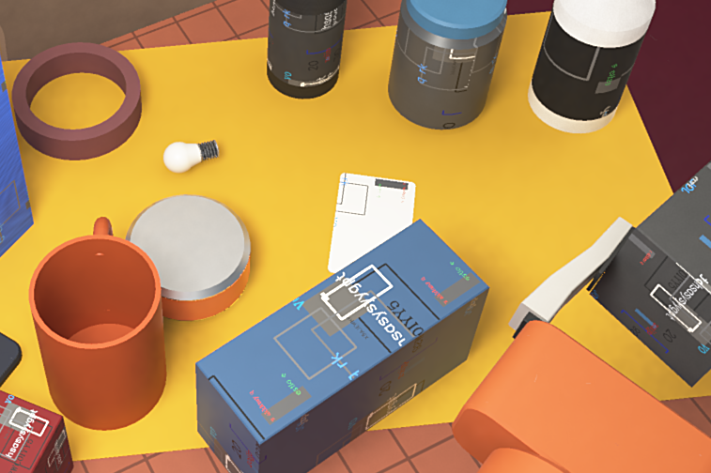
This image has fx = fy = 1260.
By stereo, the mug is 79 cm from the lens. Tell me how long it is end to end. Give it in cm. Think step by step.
Depth = 79.0 cm (as stated)
Endpoints: (82, 236), (124, 426)
Span in pixels = sqrt((124 - 82)**2 + (426 - 236)**2) = 195 px
Actual span = depth * span in pixels / focal length = 79.0 * 195 / 1260 = 12.2 cm
